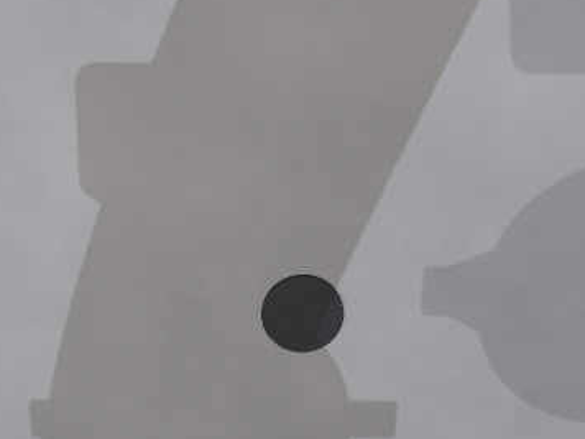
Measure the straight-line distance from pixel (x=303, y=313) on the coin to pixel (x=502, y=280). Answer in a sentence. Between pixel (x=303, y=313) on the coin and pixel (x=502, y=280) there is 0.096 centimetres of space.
It looks closer to 6 centimetres, so I'd double-check that 0.096 centimetres.
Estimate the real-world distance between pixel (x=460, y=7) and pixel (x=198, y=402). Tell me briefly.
Estimated: 13.8 centimetres.
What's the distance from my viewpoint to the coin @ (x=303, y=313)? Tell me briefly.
Looks like 19.4 centimetres.
